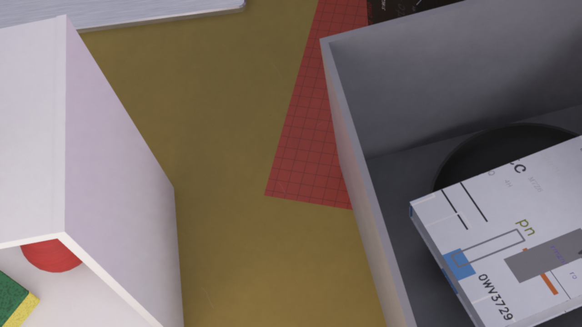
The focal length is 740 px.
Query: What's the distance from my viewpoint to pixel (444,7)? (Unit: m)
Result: Roughly 0.604 m.
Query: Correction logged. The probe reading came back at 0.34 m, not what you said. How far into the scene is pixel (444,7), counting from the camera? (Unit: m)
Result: 0.34 m from the camera.
